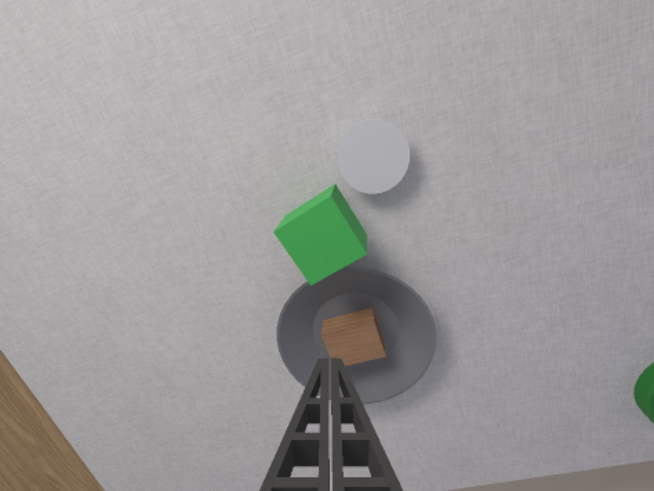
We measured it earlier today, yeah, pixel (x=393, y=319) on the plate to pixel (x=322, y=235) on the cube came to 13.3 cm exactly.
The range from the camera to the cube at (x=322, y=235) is 31.9 cm.
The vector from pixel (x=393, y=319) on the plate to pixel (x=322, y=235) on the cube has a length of 13.3 cm.
